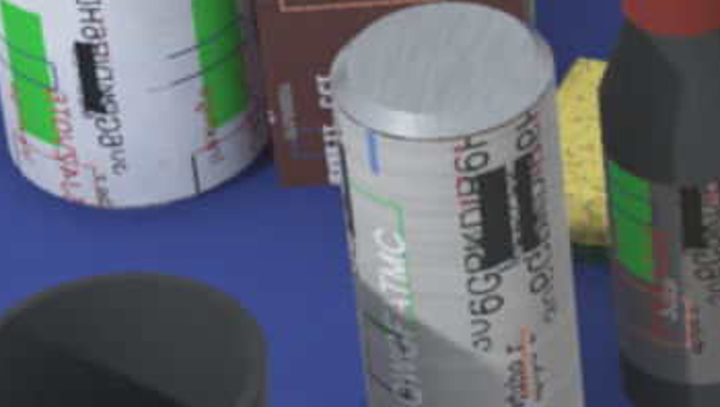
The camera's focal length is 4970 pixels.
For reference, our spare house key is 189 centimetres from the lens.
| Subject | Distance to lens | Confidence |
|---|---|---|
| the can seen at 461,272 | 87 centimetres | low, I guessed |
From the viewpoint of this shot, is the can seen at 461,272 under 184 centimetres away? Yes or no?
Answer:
yes
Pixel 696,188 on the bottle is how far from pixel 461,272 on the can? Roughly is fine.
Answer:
Straight line: 7 centimetres.
